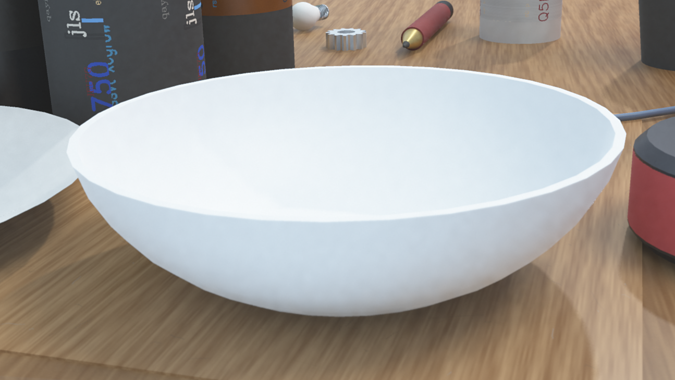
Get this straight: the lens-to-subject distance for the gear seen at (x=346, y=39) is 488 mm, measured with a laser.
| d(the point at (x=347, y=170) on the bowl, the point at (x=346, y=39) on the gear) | 226 mm |
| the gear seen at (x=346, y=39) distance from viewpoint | 488 mm |
